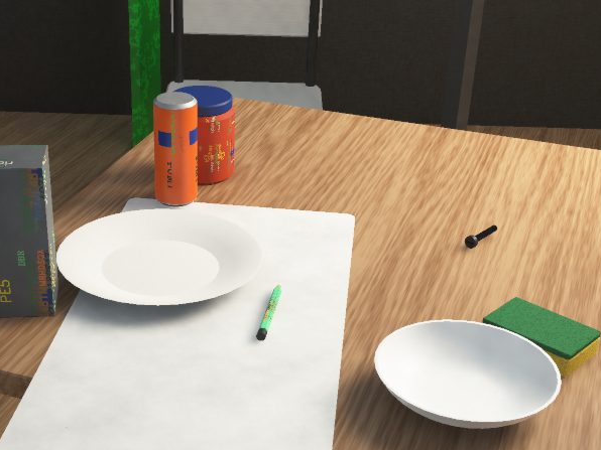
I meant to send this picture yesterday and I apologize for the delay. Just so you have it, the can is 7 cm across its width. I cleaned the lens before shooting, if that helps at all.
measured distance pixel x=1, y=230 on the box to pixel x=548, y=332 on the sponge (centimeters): 76
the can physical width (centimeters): 7
